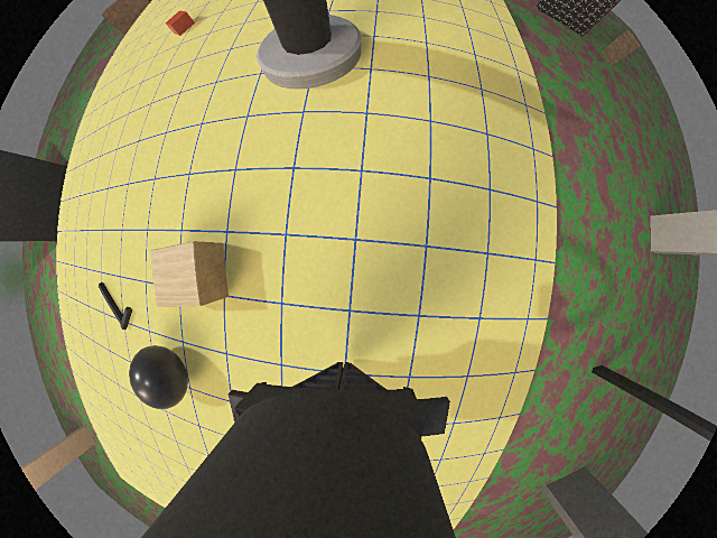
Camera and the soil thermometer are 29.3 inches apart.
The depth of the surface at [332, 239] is 6.5 inches.
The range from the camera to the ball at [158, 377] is 5.1 inches.
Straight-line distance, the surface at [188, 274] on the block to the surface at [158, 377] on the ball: 3.6 inches.
